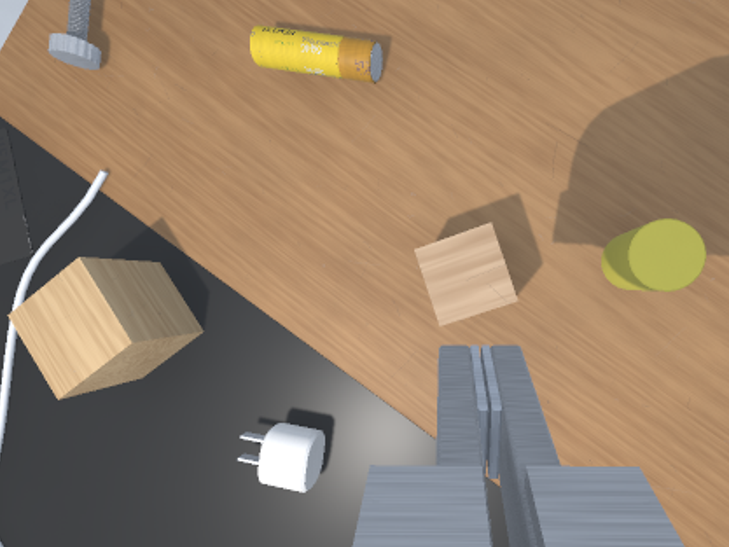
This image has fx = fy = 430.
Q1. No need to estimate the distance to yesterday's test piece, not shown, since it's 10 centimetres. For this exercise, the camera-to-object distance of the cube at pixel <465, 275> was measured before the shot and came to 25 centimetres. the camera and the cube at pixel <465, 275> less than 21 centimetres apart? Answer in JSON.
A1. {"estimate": false}

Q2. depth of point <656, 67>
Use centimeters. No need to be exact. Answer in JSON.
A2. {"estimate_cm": 26}

